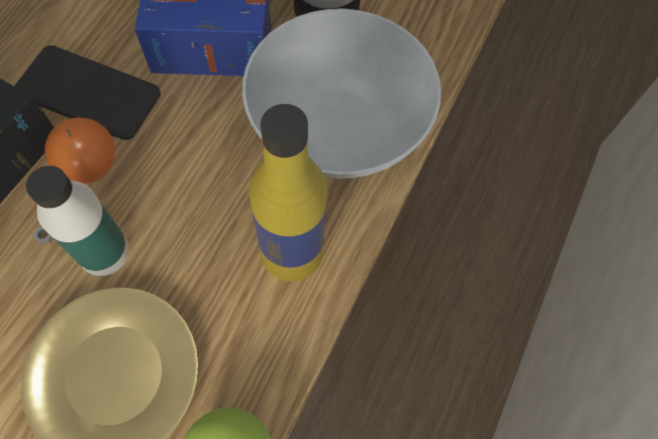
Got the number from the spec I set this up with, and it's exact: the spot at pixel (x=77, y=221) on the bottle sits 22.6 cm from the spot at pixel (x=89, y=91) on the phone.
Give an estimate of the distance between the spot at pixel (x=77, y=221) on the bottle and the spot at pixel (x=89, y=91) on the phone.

22.6 cm

